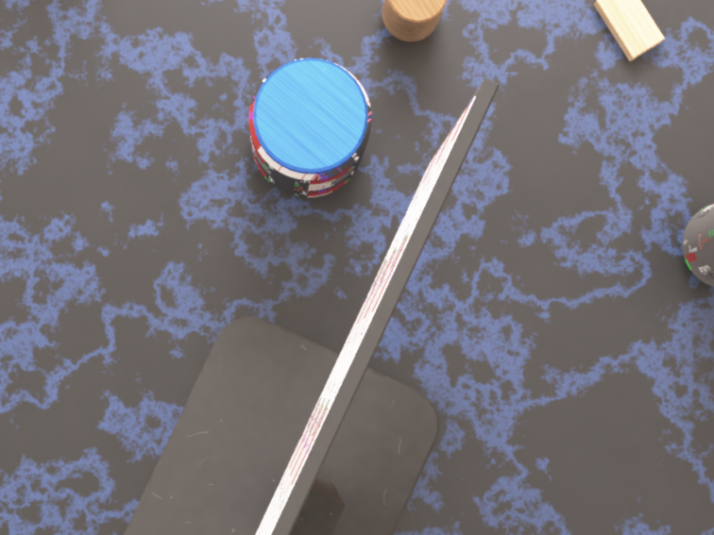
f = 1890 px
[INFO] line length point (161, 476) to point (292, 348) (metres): 0.13
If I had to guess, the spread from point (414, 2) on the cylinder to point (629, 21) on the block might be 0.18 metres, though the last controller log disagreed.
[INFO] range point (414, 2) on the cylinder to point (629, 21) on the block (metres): 0.17
